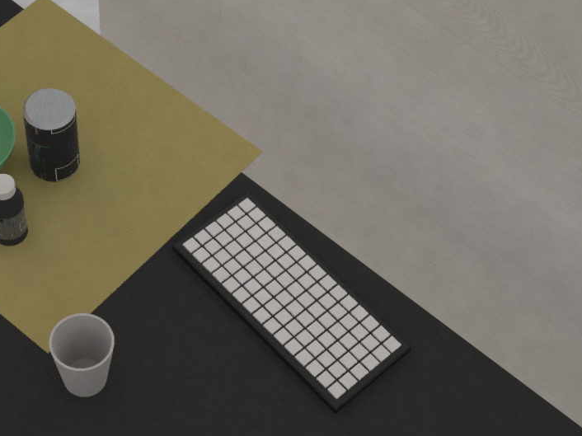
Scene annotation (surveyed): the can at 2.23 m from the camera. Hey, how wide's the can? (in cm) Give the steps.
Distance = 223.0 cm (your figure)
Endpoints: (26, 137), (77, 132)
Size in pixels = sqrt((77 - 26)^2 + (137 - 132)^2) = 51 px
Focal length ≈ 1300 px
True size = distance * size in pixels / focal length = 223.0 * 51 / 1300 = 8.7 cm
